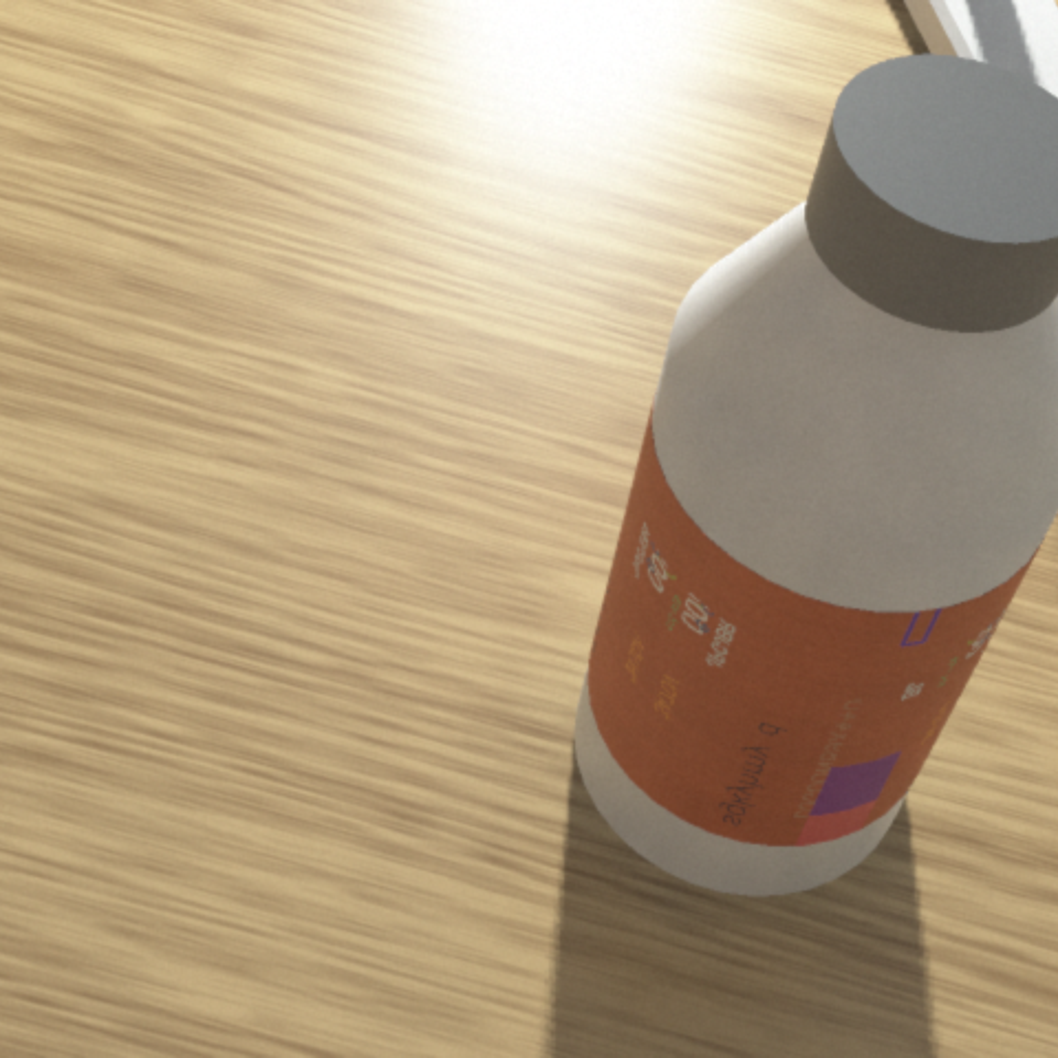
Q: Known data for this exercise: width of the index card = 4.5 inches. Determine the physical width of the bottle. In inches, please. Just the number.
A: 1.9
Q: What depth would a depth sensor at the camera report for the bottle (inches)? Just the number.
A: 8.1
